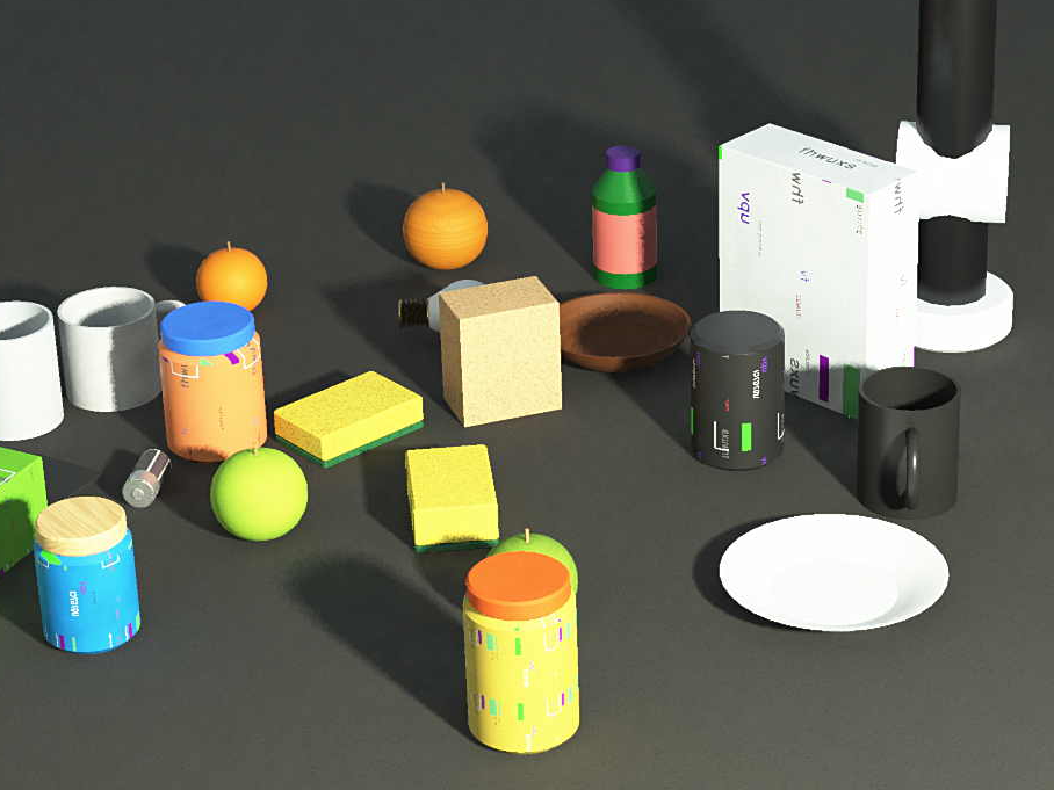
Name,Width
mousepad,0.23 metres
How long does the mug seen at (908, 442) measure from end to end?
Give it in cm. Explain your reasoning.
Depth ≈ 232.0 cm
Opposite edges: (907, 519), (910, 366)
Size in the image = sqrt((910 - 907)^2 + (519 - 366)^2) = 153 px
Focal length ≈ 3010 px
Physical size = depth * size in the image / focal length = 232.0 * 153 / 3010 = 11.8 cm
